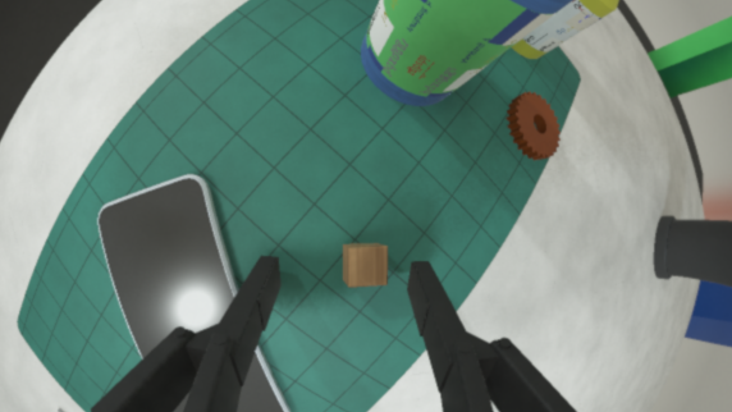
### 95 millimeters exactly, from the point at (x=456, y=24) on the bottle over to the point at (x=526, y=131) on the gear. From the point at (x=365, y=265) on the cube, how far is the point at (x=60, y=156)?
171 millimeters

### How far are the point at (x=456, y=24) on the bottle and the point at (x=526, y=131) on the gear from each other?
95 millimeters

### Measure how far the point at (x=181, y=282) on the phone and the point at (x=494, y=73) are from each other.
197 millimeters

